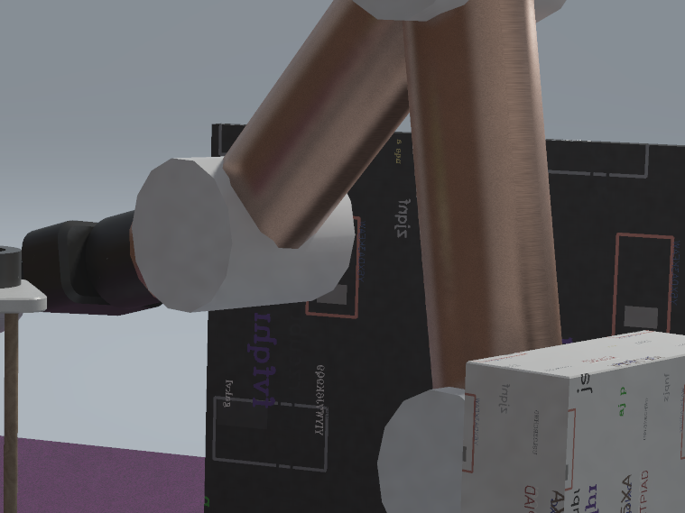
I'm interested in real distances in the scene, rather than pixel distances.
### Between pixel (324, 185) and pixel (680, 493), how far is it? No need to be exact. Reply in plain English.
The distance is about 36 centimetres.

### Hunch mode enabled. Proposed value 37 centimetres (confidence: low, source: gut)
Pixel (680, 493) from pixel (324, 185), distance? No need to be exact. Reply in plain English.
My estimate is 36 centimetres.

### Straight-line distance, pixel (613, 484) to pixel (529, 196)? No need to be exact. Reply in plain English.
Just about 24 centimetres.

